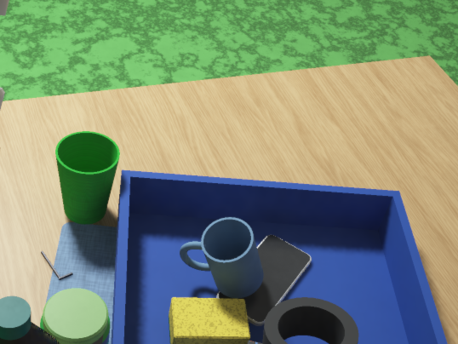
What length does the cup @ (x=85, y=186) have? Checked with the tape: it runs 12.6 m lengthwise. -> About 12.6 cm, going by the photo. Is 12.6 m a typo?
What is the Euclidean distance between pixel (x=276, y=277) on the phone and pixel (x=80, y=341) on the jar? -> 35.3 cm.
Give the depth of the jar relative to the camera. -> 76.8 cm.
